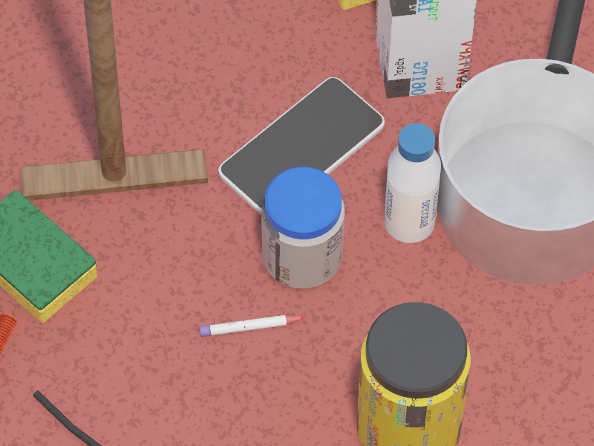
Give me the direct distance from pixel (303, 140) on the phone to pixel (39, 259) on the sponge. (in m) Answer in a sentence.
My estimate is 0.26 m.
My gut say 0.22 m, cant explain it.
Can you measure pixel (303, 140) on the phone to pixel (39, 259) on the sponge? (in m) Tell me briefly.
0.26 m
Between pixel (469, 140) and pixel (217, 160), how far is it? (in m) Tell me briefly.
Roughly 0.22 m.
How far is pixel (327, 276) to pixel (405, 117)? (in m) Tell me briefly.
Somewhere around 0.18 m.
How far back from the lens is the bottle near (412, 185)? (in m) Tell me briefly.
Maybe 2.19 m.
